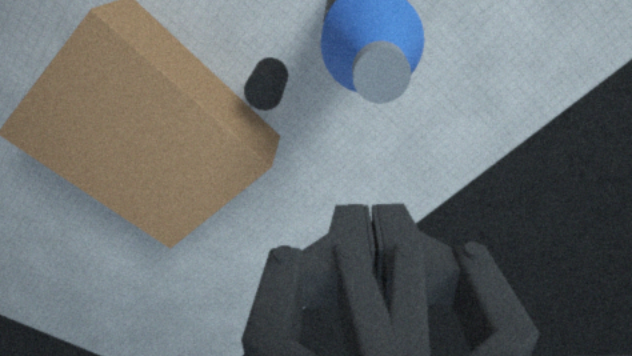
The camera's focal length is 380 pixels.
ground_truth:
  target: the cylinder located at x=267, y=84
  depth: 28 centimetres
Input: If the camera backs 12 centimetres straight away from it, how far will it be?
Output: 40 centimetres
